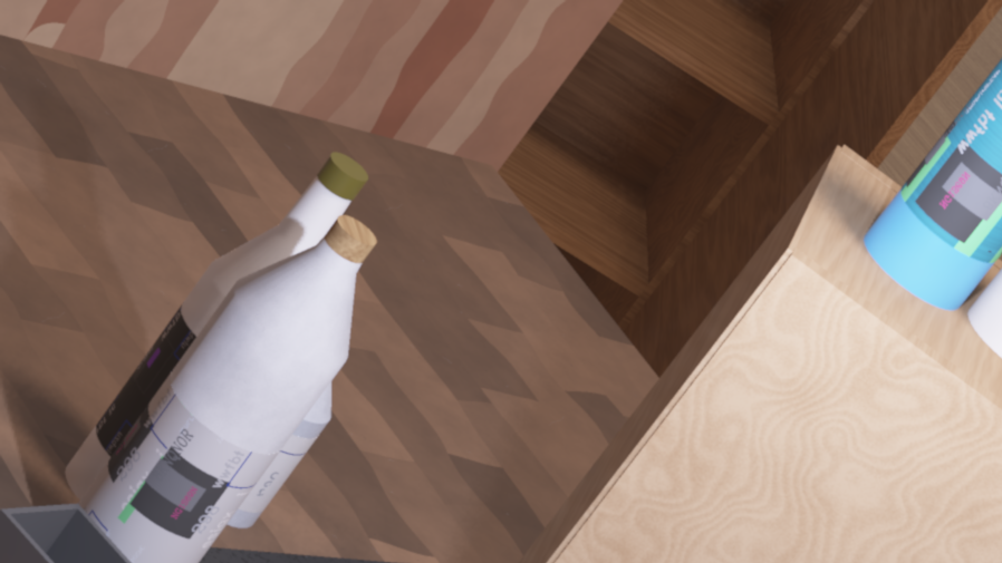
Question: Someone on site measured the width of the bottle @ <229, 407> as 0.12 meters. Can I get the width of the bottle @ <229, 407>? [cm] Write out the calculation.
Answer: Real size = 12.0 cm, as given
Answer: 12.0 cm
